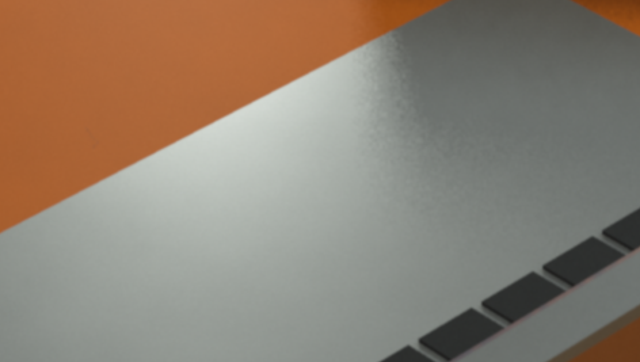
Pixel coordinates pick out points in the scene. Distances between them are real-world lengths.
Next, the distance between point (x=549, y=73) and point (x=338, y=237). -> 8.3 cm
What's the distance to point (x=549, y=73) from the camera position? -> 81 cm
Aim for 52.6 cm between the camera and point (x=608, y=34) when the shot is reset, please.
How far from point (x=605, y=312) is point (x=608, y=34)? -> 41.5 cm
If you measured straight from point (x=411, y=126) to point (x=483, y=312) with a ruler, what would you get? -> 7.1 cm
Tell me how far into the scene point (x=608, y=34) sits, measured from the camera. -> 82.4 cm
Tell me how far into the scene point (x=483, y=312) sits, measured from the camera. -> 73.4 cm
